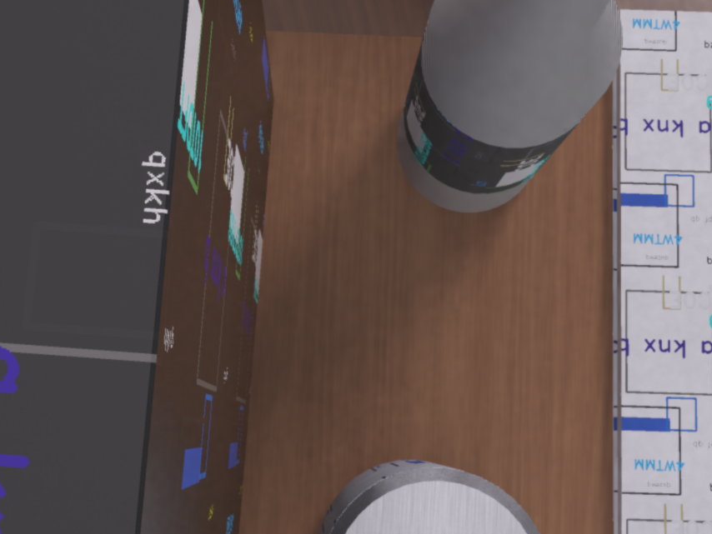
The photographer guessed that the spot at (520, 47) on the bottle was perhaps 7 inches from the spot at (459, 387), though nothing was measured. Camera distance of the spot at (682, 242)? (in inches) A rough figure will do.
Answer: The spot at (682, 242) is at a depth of 19 inches.
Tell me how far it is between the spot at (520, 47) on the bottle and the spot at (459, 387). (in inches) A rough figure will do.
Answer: A straight line from the spot at (520, 47) on the bottle to the spot at (459, 387) would be 8 inches long.
